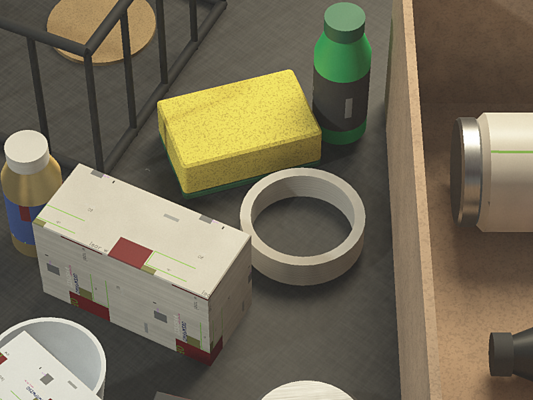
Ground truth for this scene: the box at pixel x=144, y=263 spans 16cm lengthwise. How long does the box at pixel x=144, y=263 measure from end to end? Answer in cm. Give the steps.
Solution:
Actual size ≈ 16.0 cm (your figure)
Answer: 16.0 cm
